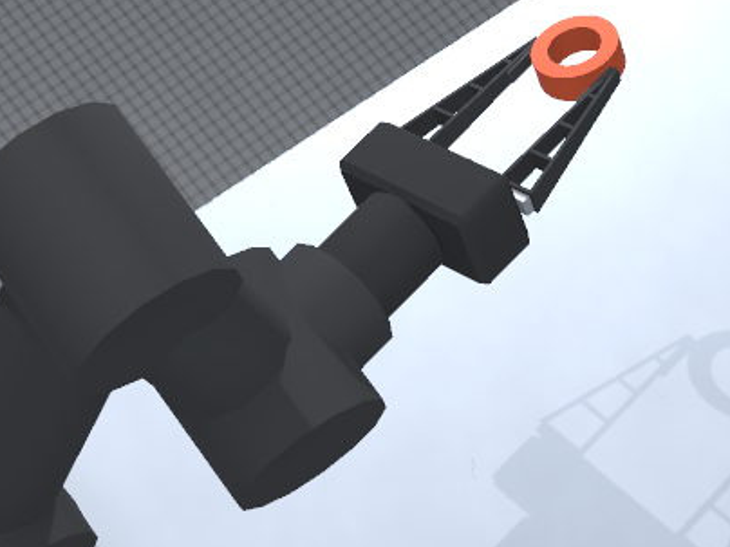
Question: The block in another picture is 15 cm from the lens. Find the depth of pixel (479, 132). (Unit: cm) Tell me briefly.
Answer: 163.4 centimetres.

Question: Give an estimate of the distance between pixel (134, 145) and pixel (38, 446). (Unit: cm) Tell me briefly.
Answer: That's roughly 19.2 centimetres.

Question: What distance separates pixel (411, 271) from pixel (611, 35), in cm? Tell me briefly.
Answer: Just about 19.3 centimetres.

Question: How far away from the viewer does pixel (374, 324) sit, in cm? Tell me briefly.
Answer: About 126.6 centimetres.

